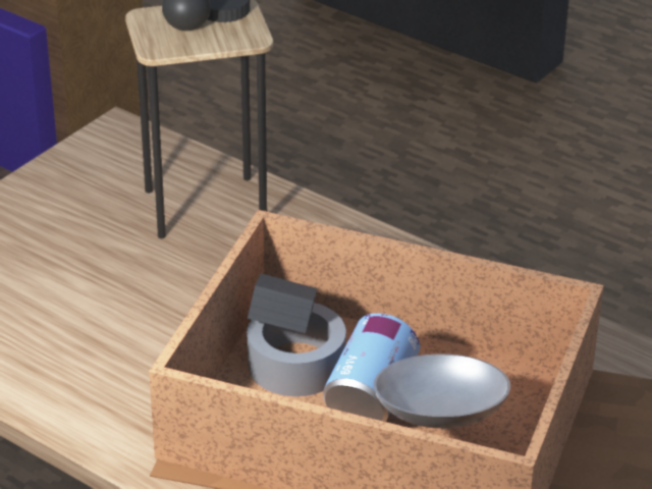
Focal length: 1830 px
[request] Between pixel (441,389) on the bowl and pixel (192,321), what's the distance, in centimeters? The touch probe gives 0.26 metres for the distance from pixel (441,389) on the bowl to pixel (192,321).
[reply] 26 cm
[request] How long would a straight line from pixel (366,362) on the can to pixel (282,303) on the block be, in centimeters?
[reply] Approx. 12 cm
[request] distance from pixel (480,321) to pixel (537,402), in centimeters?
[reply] Approx. 11 cm
